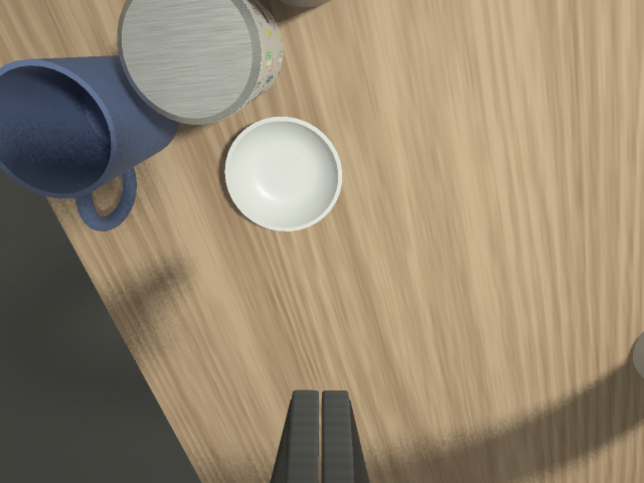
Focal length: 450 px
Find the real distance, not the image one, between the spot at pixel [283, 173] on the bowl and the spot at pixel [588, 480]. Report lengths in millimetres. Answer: 468
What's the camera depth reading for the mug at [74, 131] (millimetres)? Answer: 327
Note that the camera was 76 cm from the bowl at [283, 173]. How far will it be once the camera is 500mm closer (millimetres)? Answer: 260
